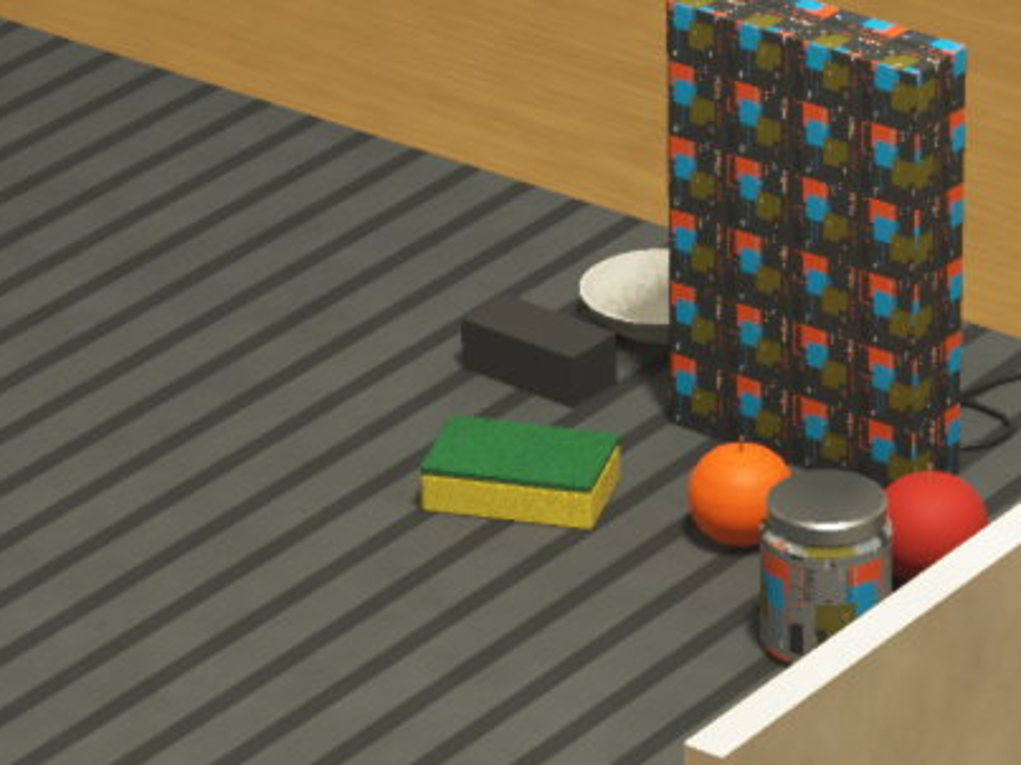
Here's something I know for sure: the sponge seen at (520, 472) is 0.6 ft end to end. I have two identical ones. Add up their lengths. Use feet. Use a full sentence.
That would be 1.2 ft.
